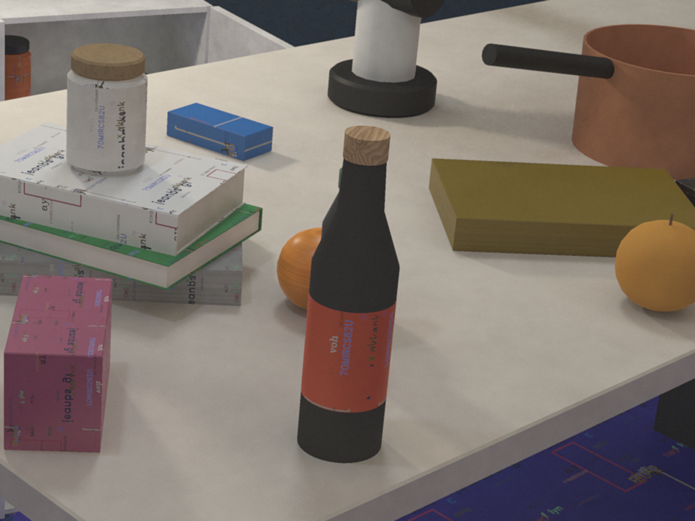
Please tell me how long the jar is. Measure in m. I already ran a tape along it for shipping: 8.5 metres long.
8.5 metres can't be right. It looks like about 0.11 metres.
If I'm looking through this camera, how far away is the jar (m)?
1.33 metres.
